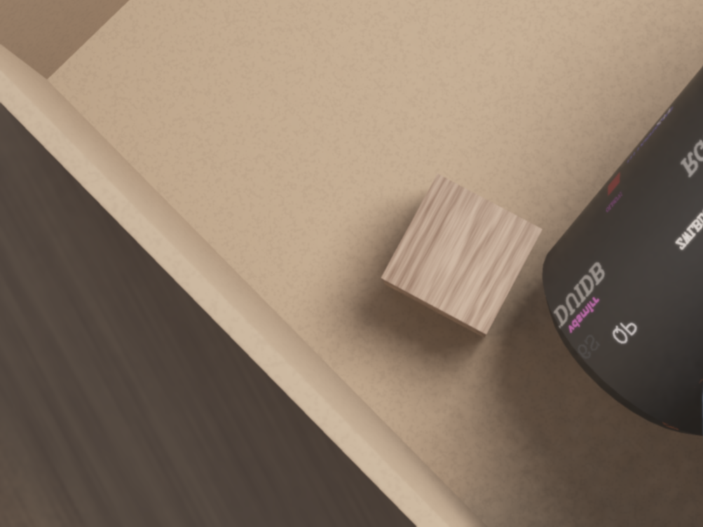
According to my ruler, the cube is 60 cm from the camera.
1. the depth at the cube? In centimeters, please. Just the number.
60
